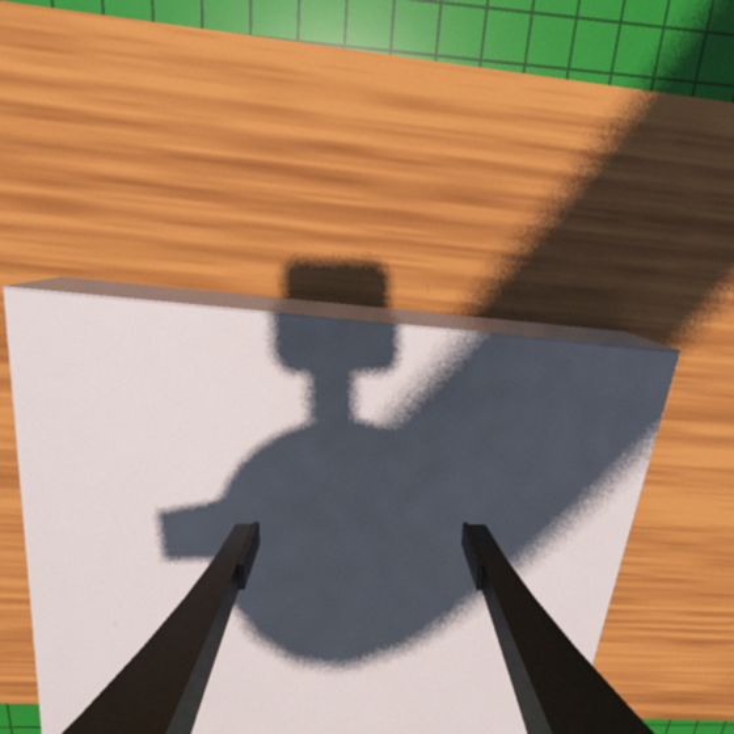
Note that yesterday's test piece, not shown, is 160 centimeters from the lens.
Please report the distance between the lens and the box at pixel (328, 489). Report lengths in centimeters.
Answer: 15.9
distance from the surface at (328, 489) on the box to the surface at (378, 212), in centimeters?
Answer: 9.5
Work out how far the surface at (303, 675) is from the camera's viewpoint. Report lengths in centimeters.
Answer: 17.9
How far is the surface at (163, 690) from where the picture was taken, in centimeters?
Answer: 7.3
